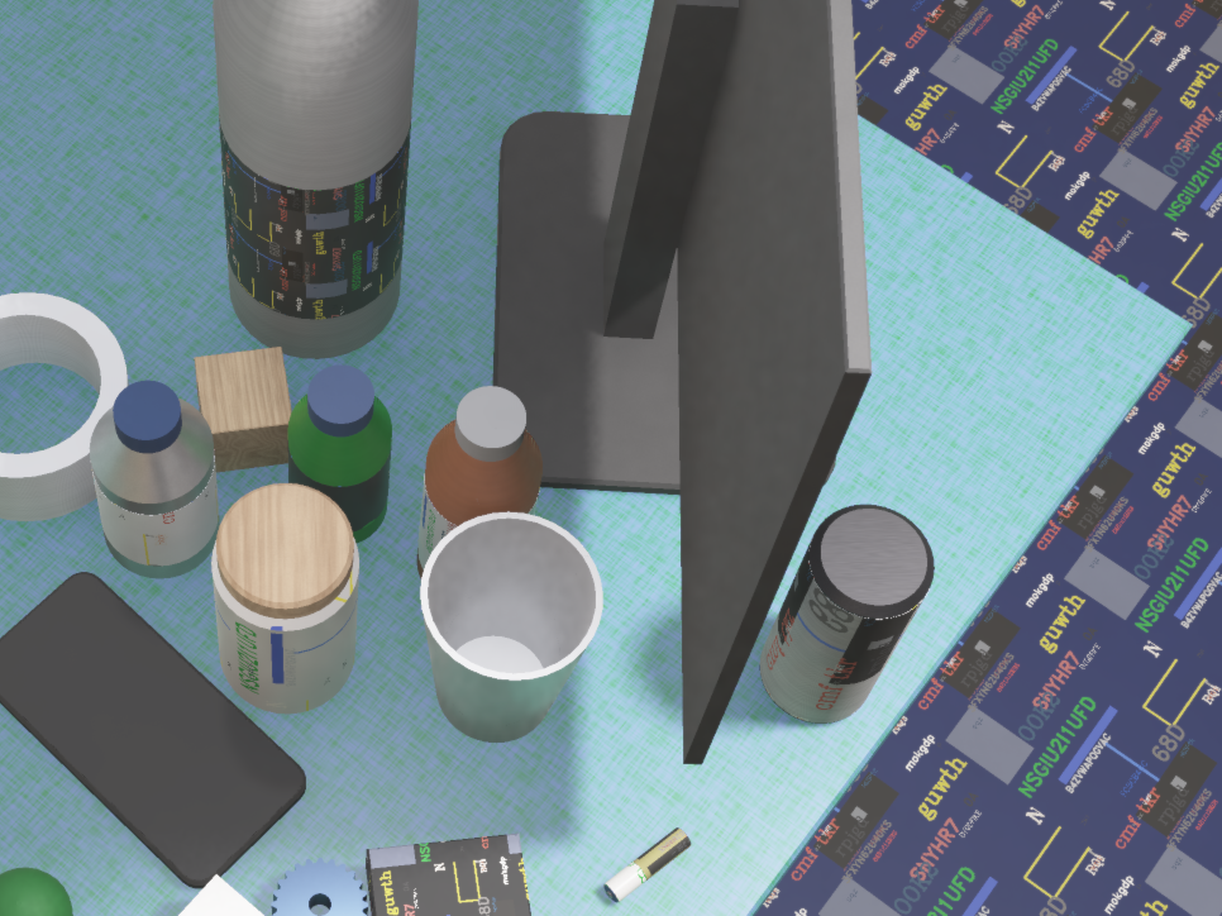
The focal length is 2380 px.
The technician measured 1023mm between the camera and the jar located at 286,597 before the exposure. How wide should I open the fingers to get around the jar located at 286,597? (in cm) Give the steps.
Distance = 102.3 cm (your figure)
Endpoints: (215, 598), (357, 598)
Size in pixels = 357 - 215 = 142 px
True size = distance * size in pixels / focal length = 102.3 * 142 / 2380 = 6.1 cm
